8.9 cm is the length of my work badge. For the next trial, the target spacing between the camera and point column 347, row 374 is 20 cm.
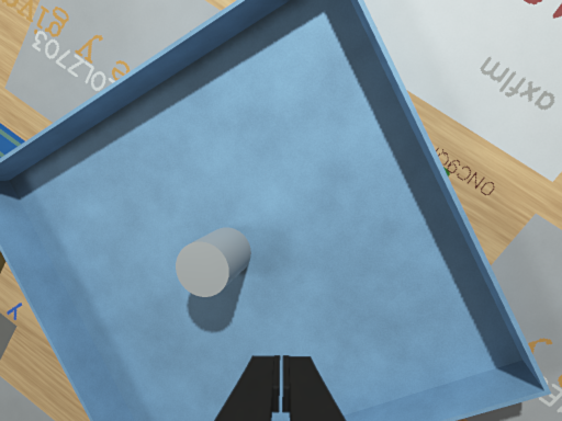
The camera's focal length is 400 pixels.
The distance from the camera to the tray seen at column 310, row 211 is 27 cm.
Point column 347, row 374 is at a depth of 28 cm.
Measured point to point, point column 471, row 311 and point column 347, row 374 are 9 cm apart.
